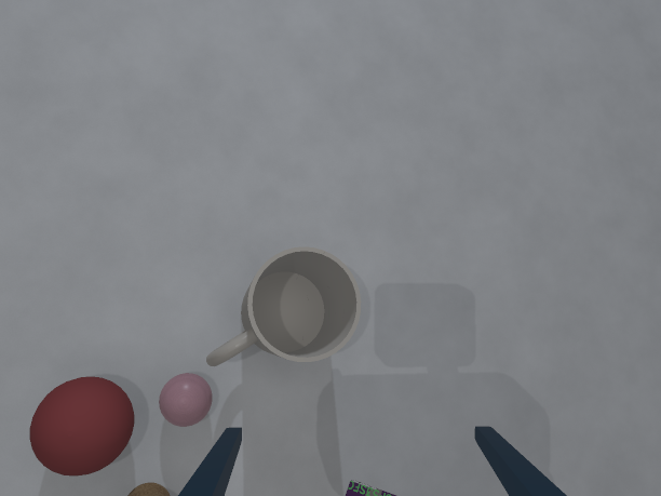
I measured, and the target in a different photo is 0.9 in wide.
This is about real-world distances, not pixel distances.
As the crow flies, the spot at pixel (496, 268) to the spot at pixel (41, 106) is 17.1 in.
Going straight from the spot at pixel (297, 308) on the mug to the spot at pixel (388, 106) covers 8.6 in.
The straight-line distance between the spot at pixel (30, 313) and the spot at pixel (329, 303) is 9.3 in.
